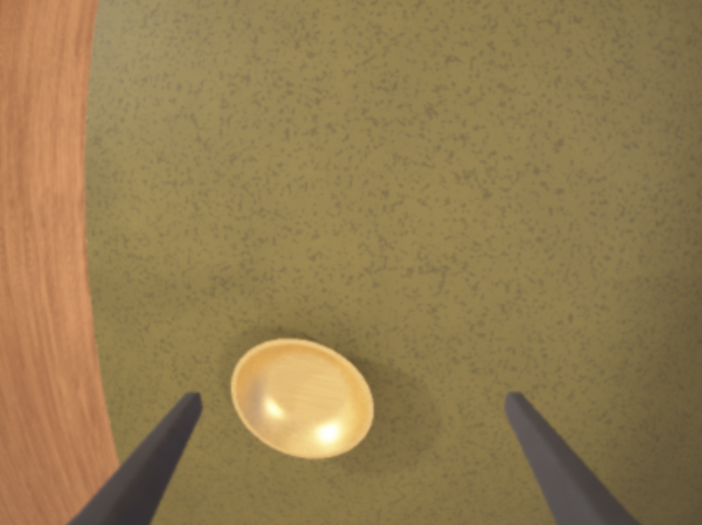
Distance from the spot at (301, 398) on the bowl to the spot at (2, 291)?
1.632 meters
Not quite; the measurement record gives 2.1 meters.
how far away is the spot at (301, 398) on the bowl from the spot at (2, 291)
2.1 meters
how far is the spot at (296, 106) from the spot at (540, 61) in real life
0.174 meters
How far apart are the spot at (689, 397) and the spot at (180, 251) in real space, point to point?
0.47 meters
